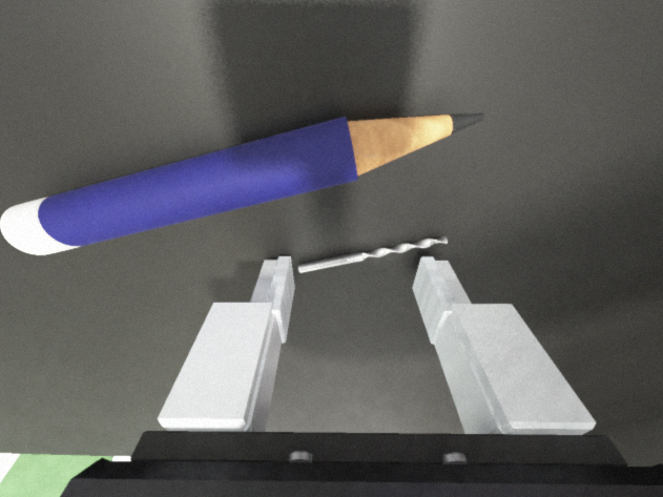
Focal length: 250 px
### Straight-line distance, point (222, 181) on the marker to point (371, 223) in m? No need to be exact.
0.06m

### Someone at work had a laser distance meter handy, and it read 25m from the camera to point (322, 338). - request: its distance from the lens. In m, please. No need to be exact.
About 0.16m, going by the photo. Is 25m a typo?

